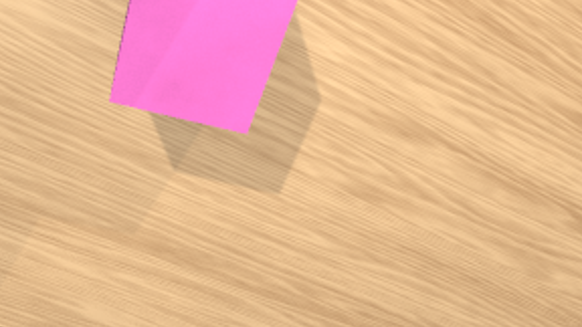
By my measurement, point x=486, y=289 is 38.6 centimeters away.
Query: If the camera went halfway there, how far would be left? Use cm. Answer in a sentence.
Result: Going by the figure you gave, it's 19.3 centimeters.
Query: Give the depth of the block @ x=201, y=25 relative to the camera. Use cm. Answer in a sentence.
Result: The camera sees the block @ x=201, y=25 at a depth of 21.5 centimeters.
